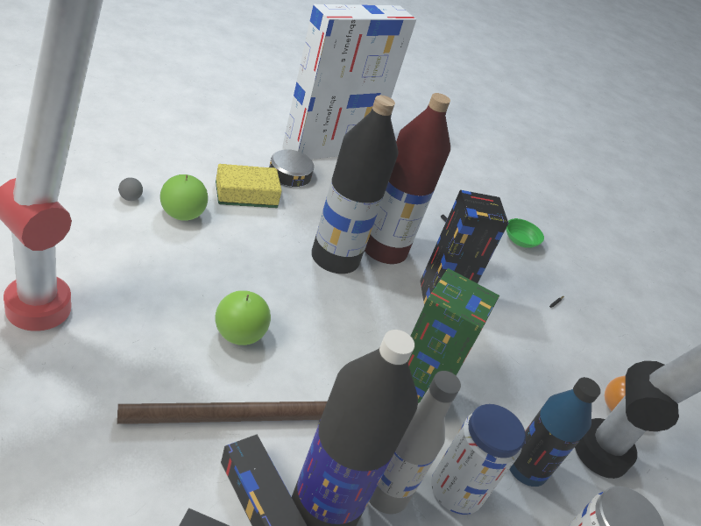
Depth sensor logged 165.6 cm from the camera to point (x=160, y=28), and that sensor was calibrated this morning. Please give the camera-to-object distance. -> 165.6 cm
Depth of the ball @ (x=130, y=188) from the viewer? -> about 113.9 cm
